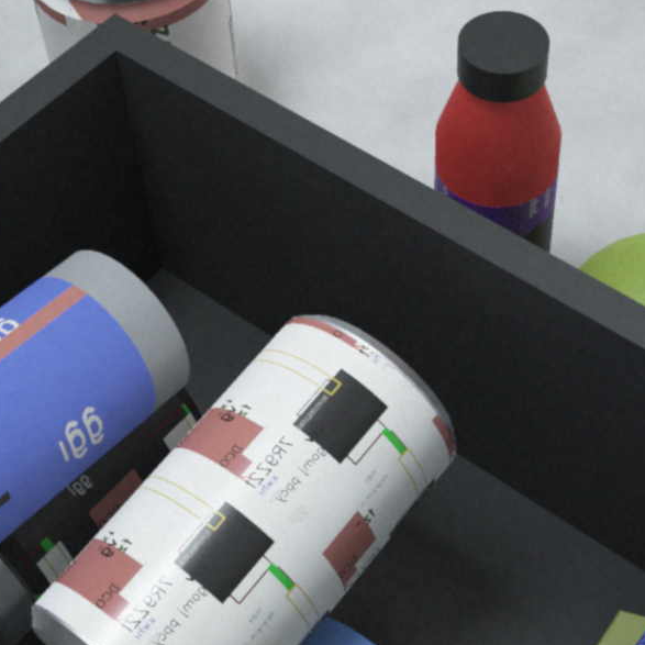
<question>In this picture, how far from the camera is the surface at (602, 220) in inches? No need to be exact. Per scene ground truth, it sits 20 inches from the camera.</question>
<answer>I'll go with the given 20 inches.</answer>
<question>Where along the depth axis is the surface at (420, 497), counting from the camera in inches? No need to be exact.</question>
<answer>Depth: 15 inches.</answer>
